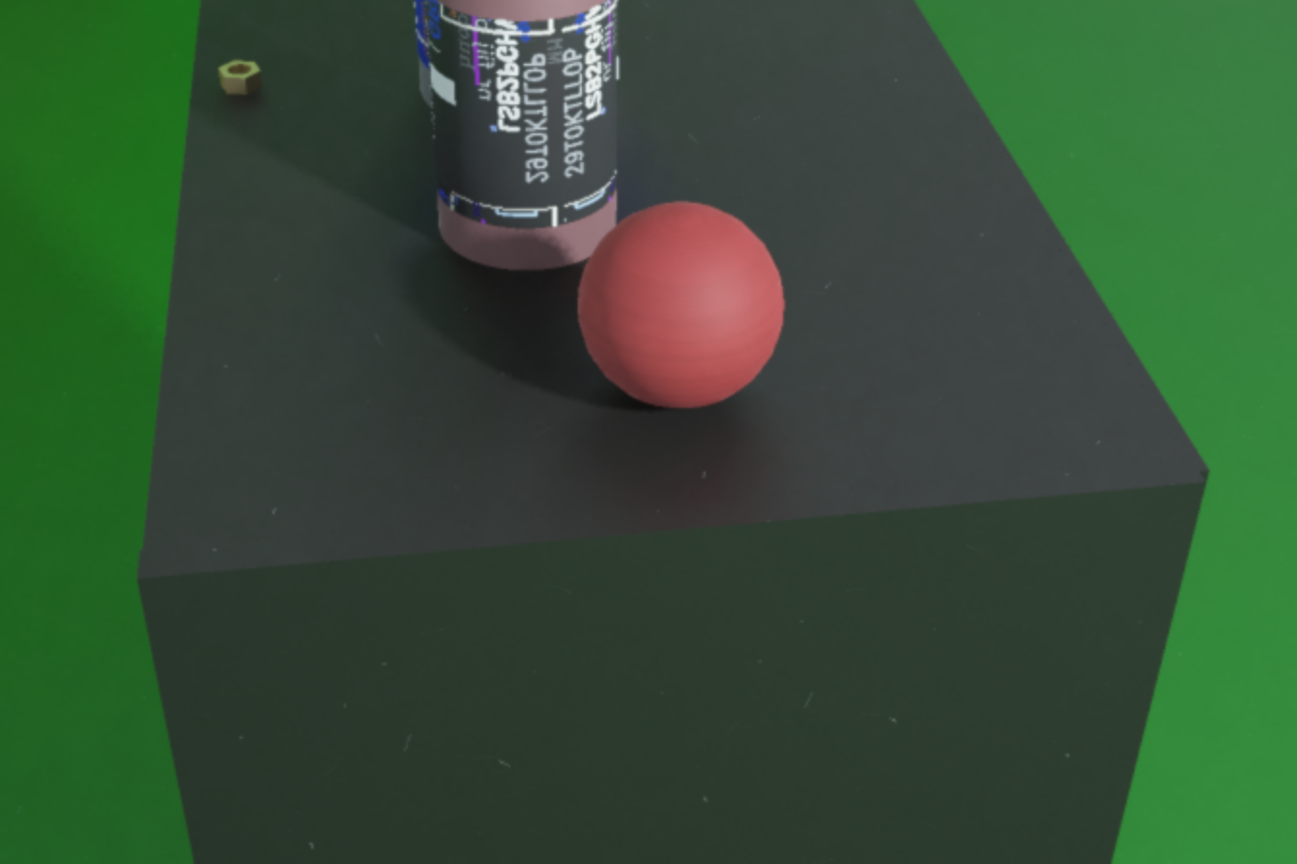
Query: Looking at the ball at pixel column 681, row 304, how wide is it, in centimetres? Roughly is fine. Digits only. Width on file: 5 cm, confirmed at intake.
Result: 5
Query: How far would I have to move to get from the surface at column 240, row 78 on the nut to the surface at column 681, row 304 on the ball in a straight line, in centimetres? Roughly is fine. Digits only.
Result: 23
